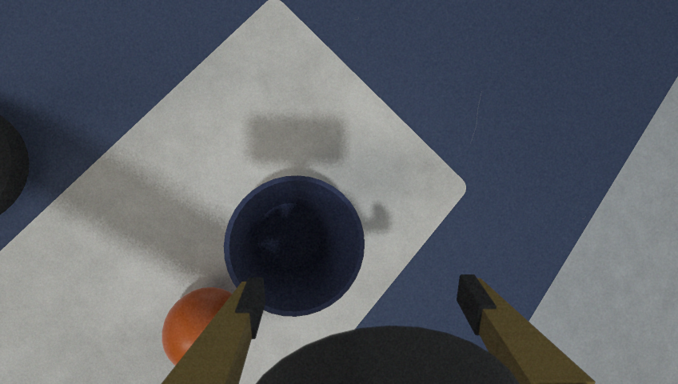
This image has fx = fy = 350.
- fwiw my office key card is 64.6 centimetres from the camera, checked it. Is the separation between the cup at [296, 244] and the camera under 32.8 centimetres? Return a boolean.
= true
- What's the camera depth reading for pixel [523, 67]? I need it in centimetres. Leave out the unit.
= 33.9
